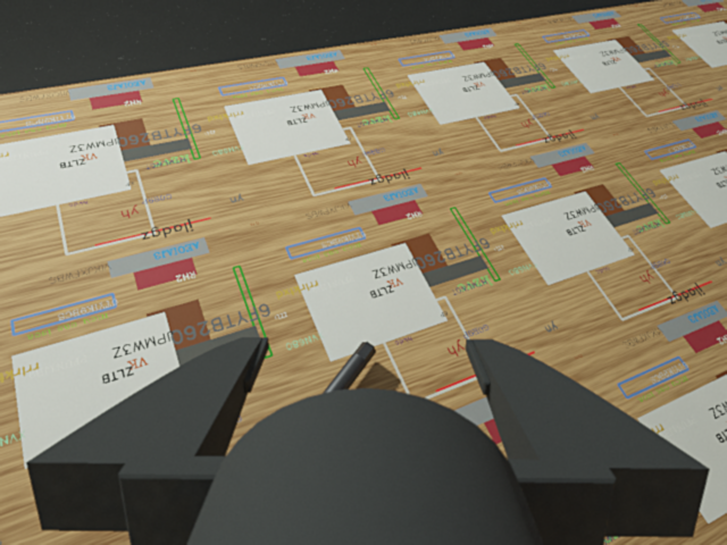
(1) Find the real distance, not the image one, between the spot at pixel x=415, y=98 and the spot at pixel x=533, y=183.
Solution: 0.117 m.
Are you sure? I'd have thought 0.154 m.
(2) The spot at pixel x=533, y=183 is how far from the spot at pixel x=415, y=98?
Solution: 0.117 m.
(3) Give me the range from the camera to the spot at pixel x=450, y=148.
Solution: 0.395 m.
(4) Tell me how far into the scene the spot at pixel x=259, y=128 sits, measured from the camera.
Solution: 0.378 m.
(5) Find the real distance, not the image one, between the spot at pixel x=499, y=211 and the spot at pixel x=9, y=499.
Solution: 0.323 m.
